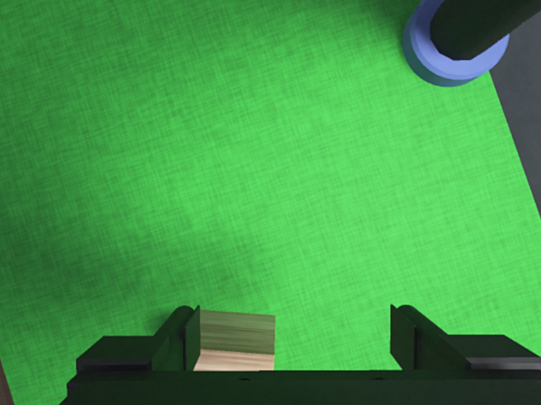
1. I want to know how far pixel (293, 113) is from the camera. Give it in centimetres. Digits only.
28.3
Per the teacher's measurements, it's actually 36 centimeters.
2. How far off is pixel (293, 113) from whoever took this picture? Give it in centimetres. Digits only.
36
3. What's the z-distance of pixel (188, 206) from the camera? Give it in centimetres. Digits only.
36.3
